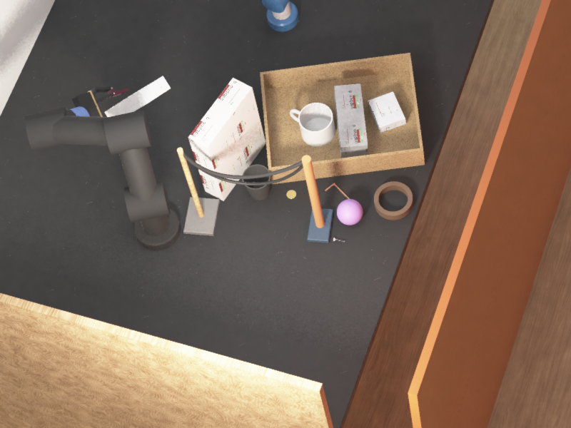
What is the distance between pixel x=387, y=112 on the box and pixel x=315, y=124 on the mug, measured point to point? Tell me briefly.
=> approx 19 cm
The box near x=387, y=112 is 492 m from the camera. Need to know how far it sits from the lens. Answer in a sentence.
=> About 492 cm, going by the photo. Is 492 m a typo?
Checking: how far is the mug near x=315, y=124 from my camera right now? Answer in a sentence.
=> It's roughly 496 cm from the lens.
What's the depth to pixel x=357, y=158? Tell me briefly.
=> 482 cm or so.
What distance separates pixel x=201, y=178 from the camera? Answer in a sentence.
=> The camera is 485 cm from pixel x=201, y=178.
